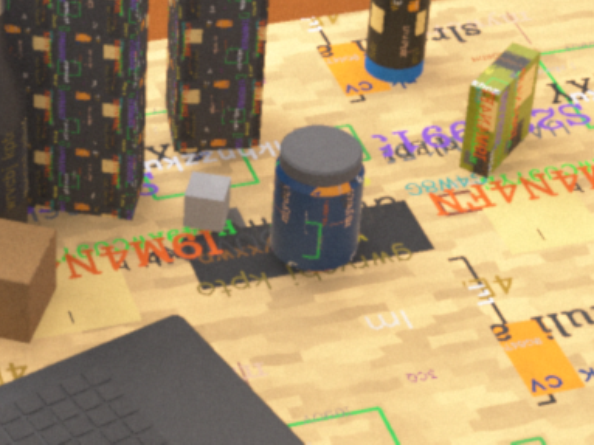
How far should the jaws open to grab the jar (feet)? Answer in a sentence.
The physical width of the jar comes out to 0.2 feet.
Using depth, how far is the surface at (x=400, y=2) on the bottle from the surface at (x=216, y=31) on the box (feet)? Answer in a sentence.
A string stretched from the surface at (x=400, y=2) on the bottle to the surface at (x=216, y=31) on the box would measure 0.7 feet.
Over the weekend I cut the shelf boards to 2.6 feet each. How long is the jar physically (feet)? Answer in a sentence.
The span of the jar along its longest direction is 0.4 feet.
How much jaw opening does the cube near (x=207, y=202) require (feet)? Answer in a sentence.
The width across the cube near (x=207, y=202) works out to 0.1 feet.
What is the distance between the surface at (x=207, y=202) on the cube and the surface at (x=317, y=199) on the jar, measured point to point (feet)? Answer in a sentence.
The straight-line distance between the surface at (x=207, y=202) on the cube and the surface at (x=317, y=199) on the jar is 0.4 feet.
